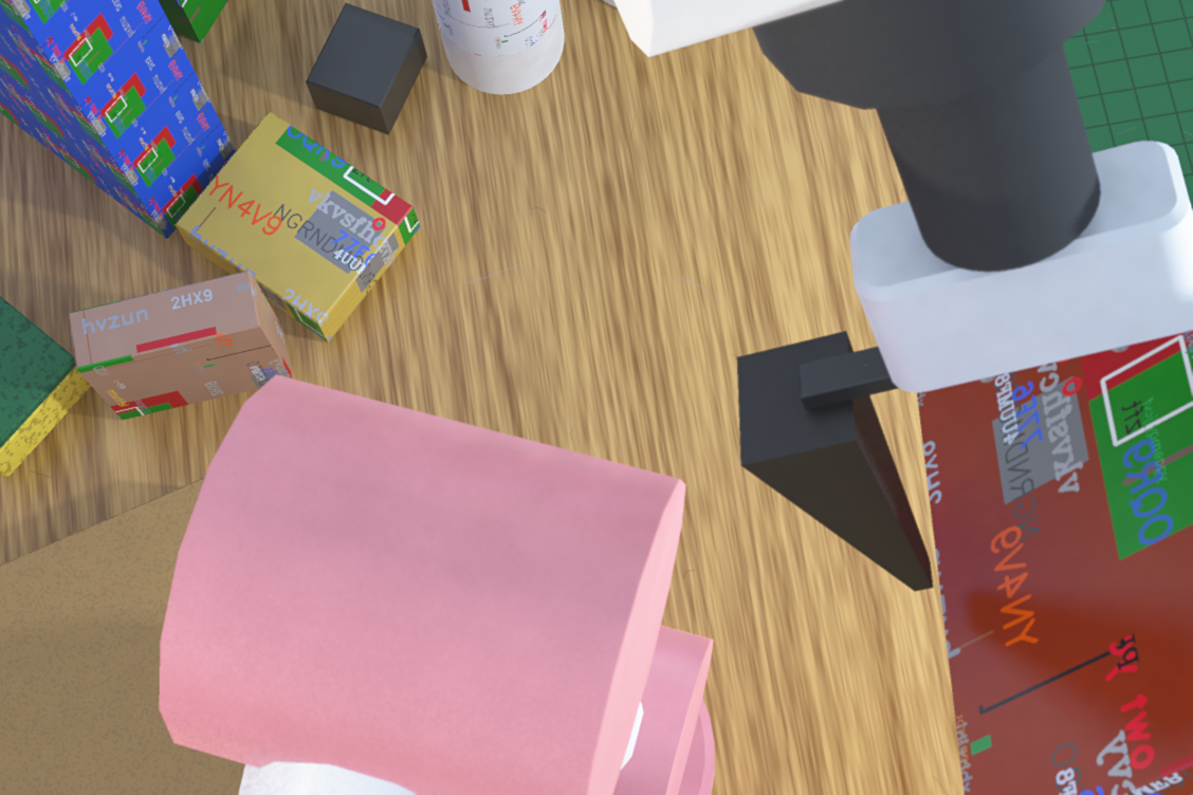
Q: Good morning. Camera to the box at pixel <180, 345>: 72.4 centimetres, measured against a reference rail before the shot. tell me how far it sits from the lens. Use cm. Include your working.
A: Depth ≈ 72.4 cm, as given
Answer: 72.4 cm
